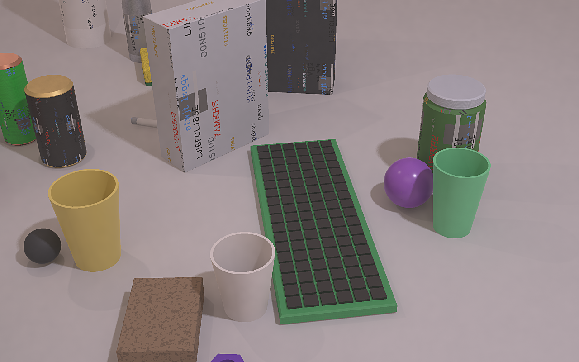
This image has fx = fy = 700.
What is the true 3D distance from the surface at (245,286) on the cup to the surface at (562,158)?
57 centimetres
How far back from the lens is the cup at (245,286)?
73 centimetres
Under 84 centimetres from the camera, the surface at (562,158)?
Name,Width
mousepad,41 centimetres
no
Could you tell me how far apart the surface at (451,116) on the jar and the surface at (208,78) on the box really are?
33 centimetres
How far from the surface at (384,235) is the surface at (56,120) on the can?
48 centimetres
